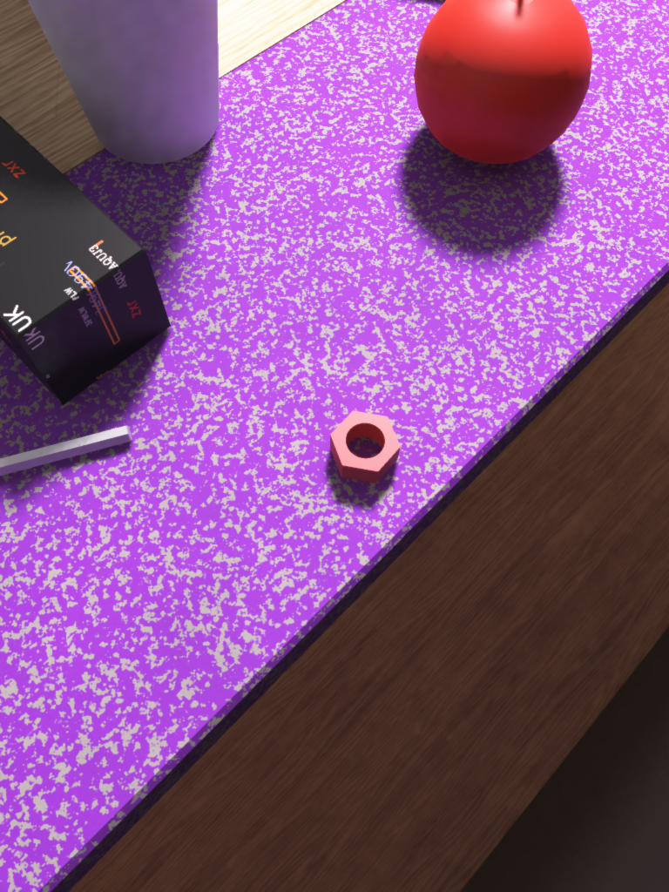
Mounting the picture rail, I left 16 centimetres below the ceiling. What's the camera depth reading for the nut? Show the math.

True size ≈ 2.2 cm
Endpoints: (330, 441), (398, 453)
Size in pixels = √((398 - 330)² + (453 - 441)²) = 69 px
Focal length ≈ 730 px
Distance from the camera = focal length · true size / size in pixels = 730 · 2.2 / 69 = 23.3 cm
